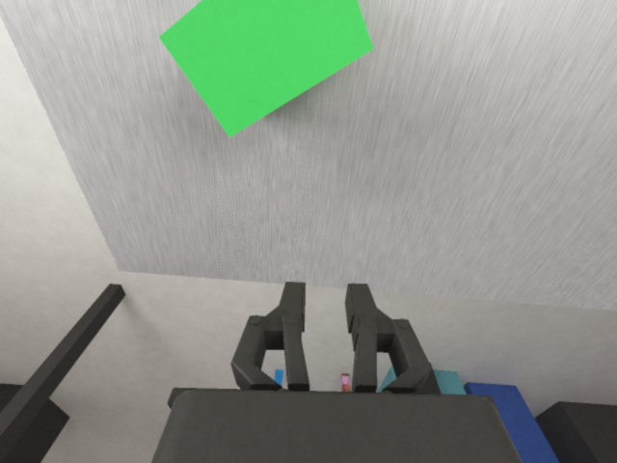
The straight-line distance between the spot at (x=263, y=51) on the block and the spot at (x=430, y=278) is 30 centimeters.
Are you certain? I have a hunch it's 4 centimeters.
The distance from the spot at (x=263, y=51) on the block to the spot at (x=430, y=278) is 30 centimeters.
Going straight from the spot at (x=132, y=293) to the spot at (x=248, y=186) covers 137 centimeters.
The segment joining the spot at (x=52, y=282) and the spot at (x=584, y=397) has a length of 324 centimeters.
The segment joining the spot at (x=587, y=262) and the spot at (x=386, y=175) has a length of 27 centimeters.
